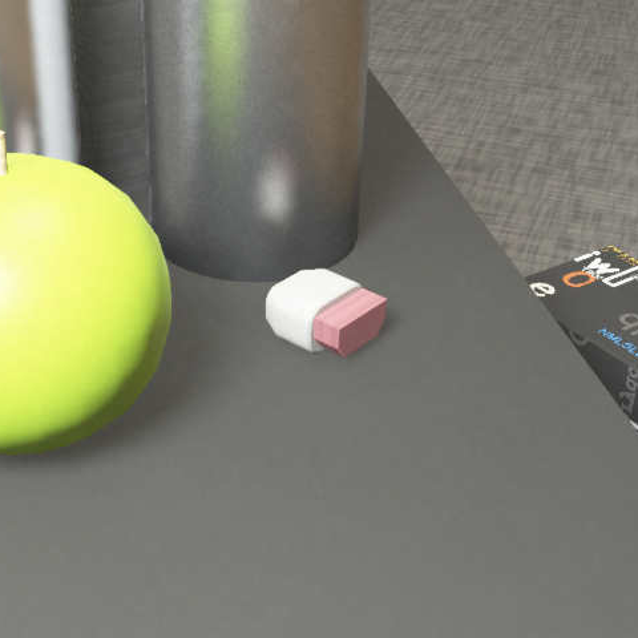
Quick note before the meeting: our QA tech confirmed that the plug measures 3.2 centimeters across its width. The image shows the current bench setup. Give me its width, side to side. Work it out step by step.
Real size ≈ 3.2 cm (as stated)
So the width is 3.2 cm.
